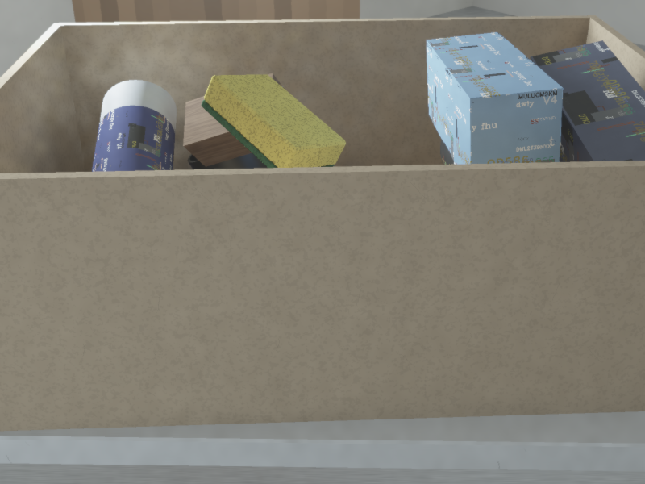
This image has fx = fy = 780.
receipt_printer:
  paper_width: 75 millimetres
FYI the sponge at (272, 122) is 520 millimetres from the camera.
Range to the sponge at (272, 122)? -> 520 millimetres
